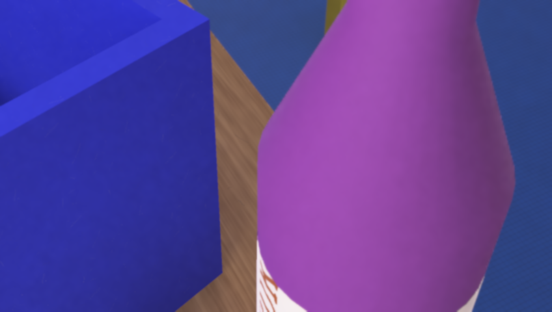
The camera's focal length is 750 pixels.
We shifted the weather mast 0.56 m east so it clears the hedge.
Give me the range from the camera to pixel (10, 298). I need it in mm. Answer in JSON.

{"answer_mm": 295}

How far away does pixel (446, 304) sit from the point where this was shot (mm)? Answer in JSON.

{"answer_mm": 220}

